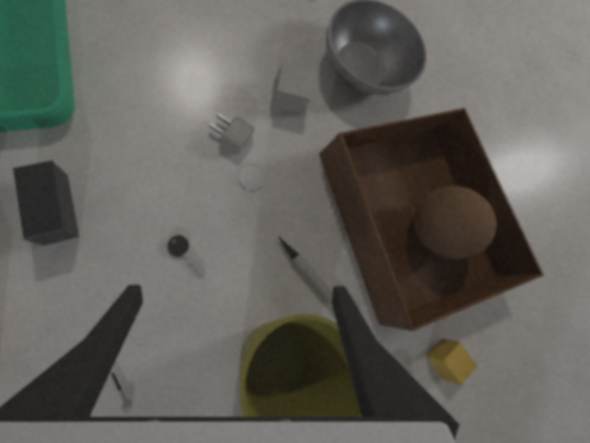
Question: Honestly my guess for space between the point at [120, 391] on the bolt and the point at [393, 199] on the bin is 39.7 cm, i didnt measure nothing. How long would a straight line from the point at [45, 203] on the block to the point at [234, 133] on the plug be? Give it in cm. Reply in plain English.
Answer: It comes to 15.8 cm.

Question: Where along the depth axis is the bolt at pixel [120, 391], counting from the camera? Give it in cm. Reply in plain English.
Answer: Somewhere near 25.5 cm.

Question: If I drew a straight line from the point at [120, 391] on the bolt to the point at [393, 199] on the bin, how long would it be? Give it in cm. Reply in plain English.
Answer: I get 29 cm.

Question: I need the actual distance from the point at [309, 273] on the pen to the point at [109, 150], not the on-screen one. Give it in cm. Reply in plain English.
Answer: Somewhere around 20.8 cm.

